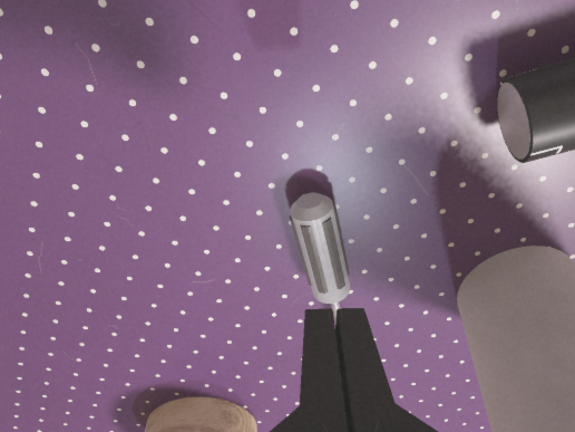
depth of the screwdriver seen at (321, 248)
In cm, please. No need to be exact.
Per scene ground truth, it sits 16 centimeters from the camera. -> 16
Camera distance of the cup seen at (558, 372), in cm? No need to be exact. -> 14
